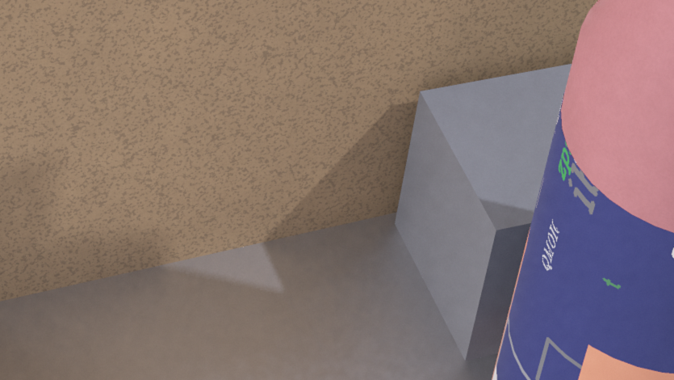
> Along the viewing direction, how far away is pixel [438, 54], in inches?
21.1 in
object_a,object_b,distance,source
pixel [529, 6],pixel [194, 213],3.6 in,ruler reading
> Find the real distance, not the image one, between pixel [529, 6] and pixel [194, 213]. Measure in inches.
3.6 in
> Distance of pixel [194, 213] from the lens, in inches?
21.5 in
